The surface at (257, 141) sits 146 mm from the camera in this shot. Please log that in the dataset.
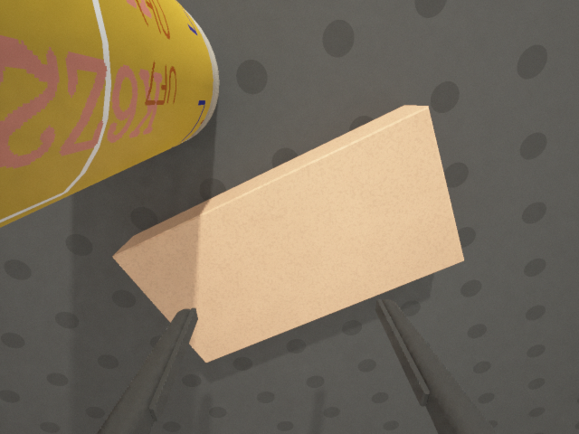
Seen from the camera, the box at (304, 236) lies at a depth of 142 mm.
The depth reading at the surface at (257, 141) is 146 mm.
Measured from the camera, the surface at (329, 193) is 133 mm away.
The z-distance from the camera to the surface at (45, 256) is 166 mm.
